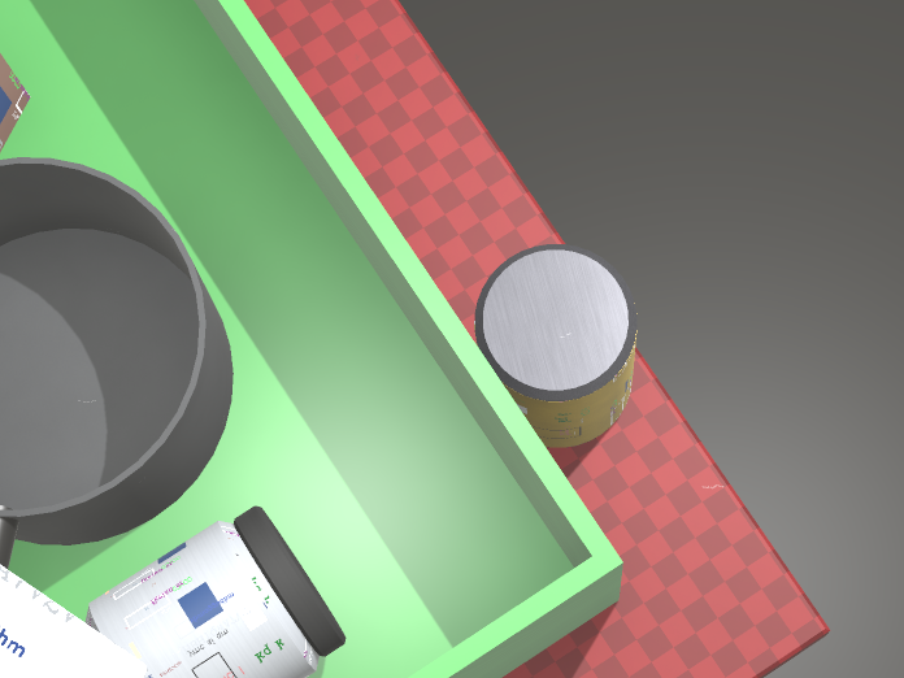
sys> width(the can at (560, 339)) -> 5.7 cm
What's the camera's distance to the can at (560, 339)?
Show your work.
Real span ≈ 5.7 cm (your figure)
Endpoints: (501, 382), (630, 295)
Span in pixels = √((630 − 501)² + (382 − 295)²) = 156 px
Focal length ≈ 2150 px
Depth = focal length × real span / span in pixels = 2150 × 5.7 / 156 = 78.6 cm
